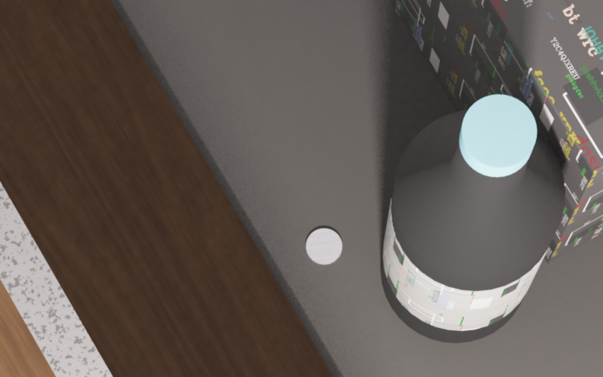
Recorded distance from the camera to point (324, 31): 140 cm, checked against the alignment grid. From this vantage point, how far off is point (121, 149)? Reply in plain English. Measured from the camera, point (121, 149) is 213.3 cm away.
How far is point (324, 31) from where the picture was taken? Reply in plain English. Point (324, 31) is at a depth of 140 cm.
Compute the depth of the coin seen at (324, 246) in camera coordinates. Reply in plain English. The range from the camera to the coin seen at (324, 246) is 137.3 cm.
